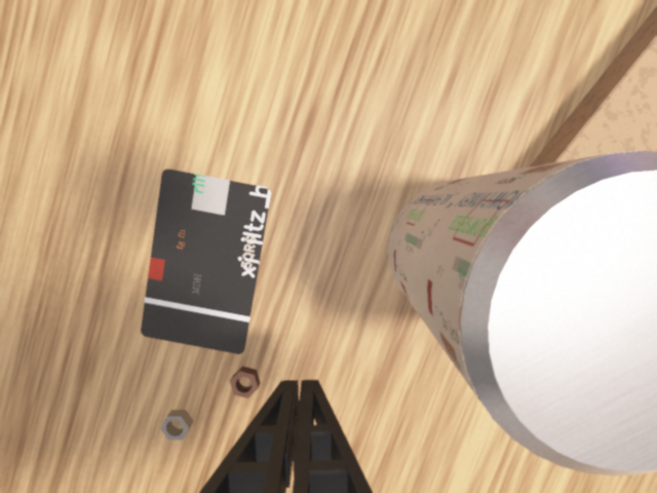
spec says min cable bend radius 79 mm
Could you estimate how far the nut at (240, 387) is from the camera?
203 mm
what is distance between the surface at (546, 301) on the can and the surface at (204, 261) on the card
161 mm
